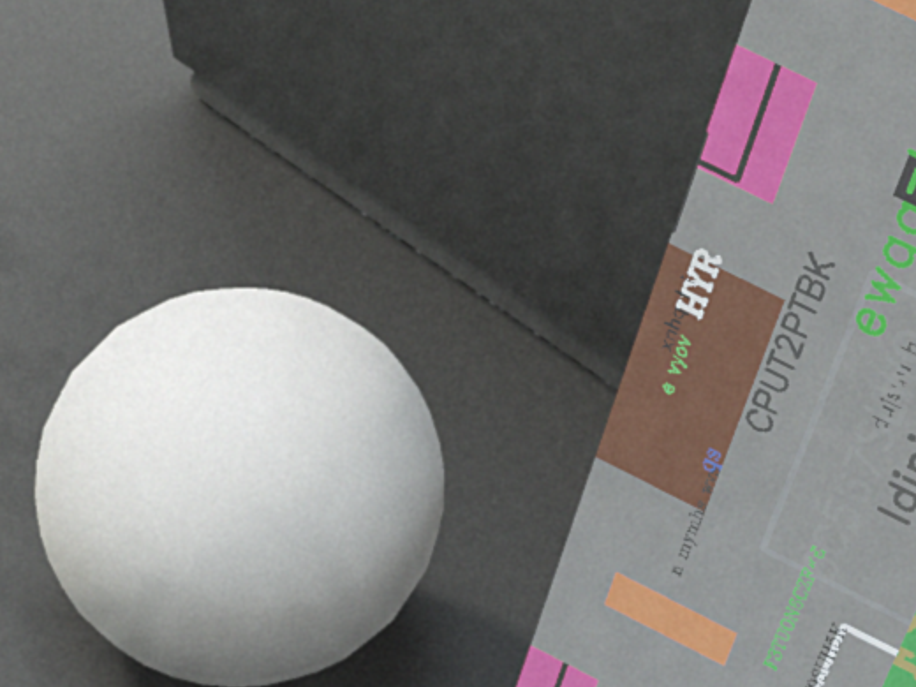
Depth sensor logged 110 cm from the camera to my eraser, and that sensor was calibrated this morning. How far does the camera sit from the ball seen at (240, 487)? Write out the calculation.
Real size ≈ 5.5 cm
Endpoints: (59, 578), (421, 397)
Apparent size = √((421 - 59)² + (578 - 397)²) = 405 px
Focal length ≈ 2430 px
Distance from the camera = focal length · real size / apparent size = 2430 · 5.5 / 405 = 33.0 cm
